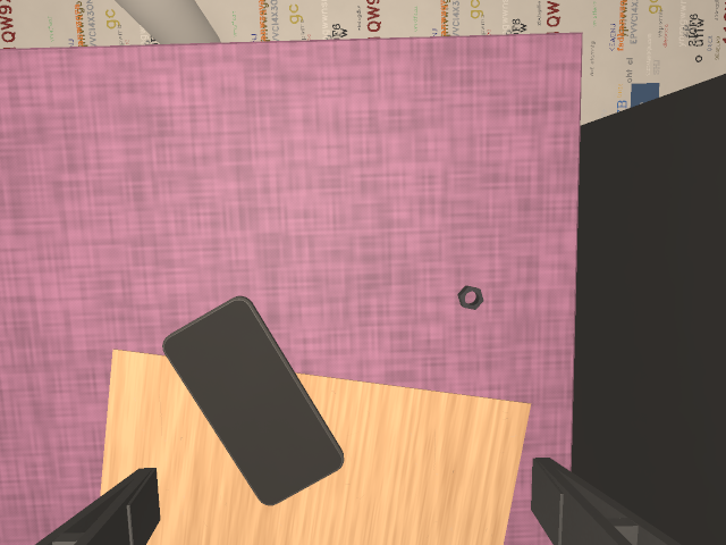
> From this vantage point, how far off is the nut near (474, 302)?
36.4 cm
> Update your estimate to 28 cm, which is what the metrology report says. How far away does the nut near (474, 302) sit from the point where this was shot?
28 cm
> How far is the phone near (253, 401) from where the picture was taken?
27.5 cm
